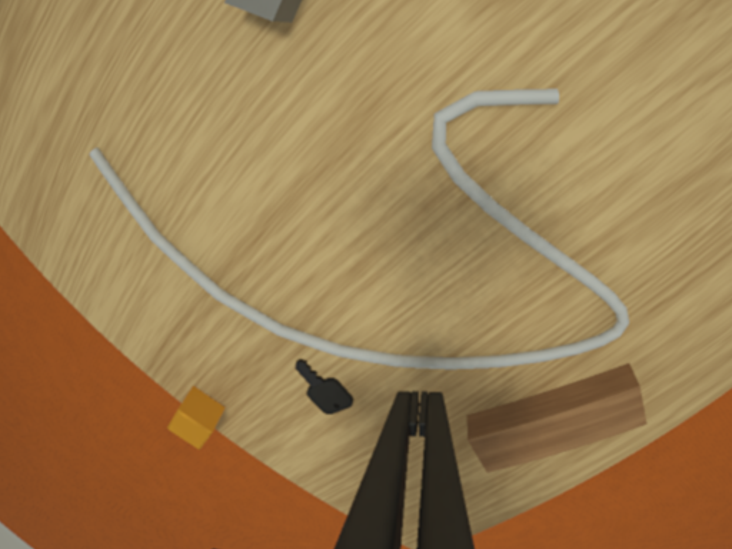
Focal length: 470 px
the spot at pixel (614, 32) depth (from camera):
0.155 m
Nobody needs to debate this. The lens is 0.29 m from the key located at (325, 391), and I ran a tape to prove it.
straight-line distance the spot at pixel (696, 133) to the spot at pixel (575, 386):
0.162 m
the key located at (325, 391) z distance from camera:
0.29 m
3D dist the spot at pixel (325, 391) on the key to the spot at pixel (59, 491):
2.859 m
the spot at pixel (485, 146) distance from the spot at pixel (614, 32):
0.082 m
